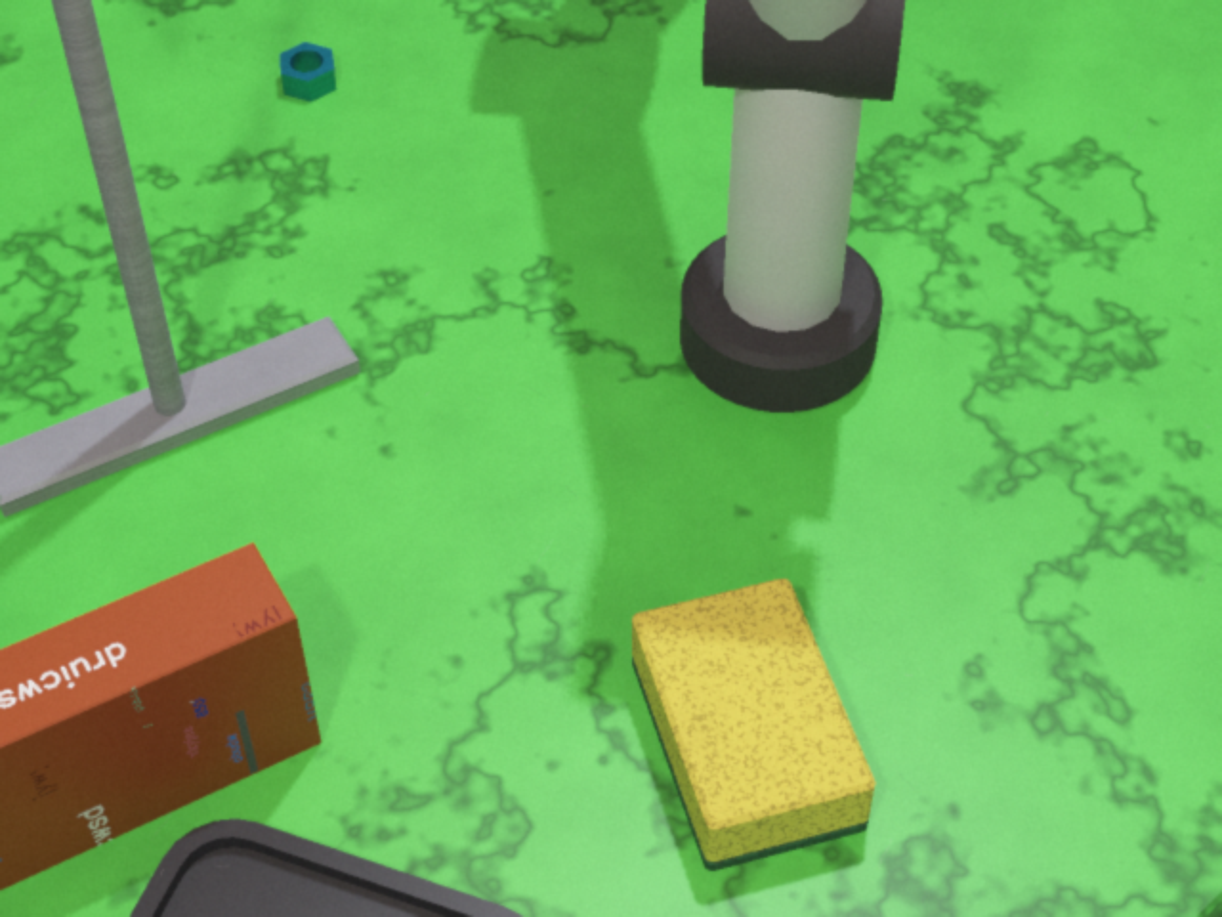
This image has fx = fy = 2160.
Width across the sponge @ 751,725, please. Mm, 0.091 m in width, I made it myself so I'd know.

0.091 m wide.

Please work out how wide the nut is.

0.034 m wide.

